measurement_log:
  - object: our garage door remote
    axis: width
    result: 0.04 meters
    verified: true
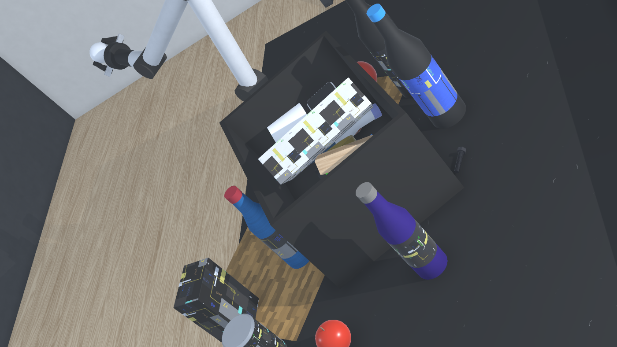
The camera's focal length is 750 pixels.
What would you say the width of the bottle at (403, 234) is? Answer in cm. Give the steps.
Distance from the camera ≈ 122.8 cm
Edge pixels: (387, 241), (413, 217)
Size in pixels = √((413 - 387)² + (241 - 217)²) = 35 px
True size = distance from the camera × size in pixels / focal length = 122.8 × 35 / 750 = 5.7 cm
